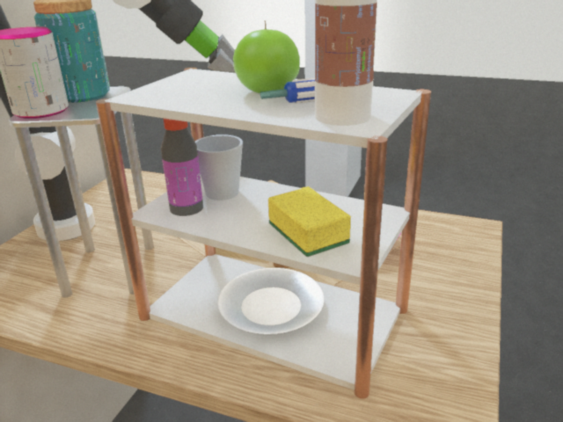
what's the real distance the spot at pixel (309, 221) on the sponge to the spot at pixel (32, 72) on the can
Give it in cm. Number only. 41.3
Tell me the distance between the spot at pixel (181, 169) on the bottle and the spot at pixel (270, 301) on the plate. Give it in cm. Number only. 25.3
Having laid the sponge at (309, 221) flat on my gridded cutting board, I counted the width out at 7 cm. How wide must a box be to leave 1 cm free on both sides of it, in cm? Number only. 9
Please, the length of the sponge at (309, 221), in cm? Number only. 10.3
